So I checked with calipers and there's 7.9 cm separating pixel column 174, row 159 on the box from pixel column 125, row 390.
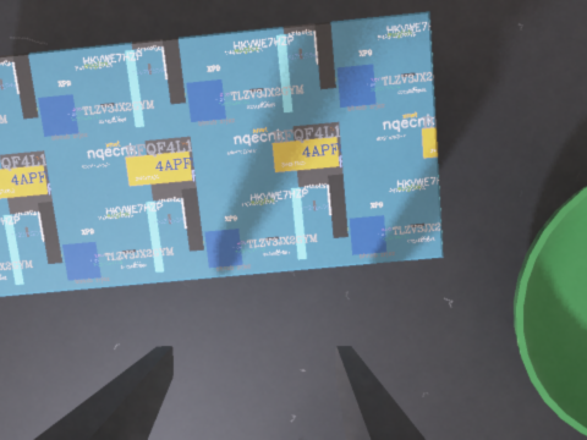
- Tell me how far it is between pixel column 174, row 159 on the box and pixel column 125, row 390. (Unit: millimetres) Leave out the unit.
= 79
